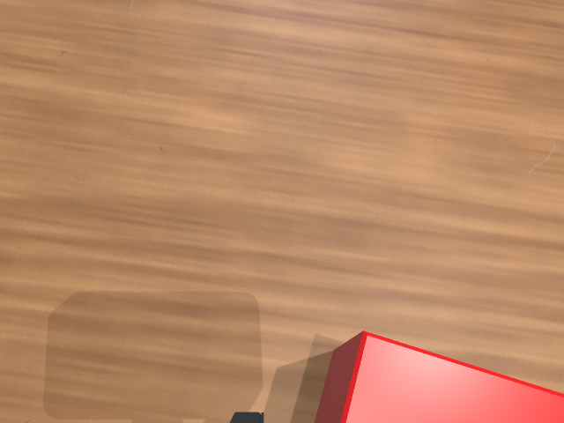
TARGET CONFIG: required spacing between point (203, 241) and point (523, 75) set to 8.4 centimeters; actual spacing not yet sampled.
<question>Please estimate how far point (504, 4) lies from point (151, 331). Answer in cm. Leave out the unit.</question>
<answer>24</answer>
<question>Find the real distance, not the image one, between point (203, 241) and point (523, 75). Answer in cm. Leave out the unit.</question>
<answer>17.7</answer>
